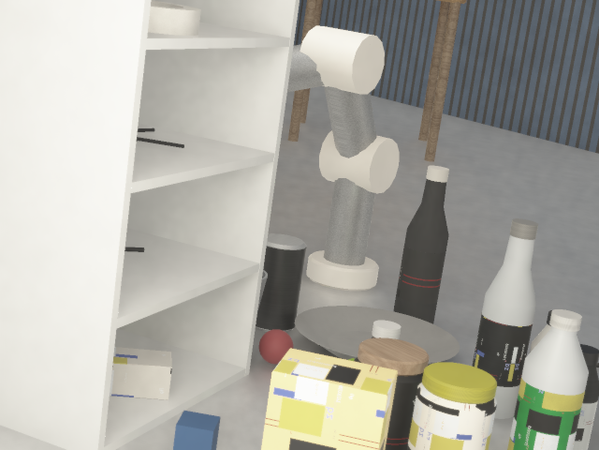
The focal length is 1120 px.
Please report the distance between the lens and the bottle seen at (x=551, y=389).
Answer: Its depth is about 43.6 inches.
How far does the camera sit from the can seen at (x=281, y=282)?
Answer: 58.4 inches.
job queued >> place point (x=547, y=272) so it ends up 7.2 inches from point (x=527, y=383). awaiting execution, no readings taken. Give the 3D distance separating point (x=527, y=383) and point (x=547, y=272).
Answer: I get 37.2 inches.
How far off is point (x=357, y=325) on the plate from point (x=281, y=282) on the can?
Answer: About 5.7 inches.
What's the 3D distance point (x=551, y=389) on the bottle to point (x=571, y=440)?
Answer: Just about 2.5 inches.
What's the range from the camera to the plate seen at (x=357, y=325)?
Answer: I'd say 61.3 inches.
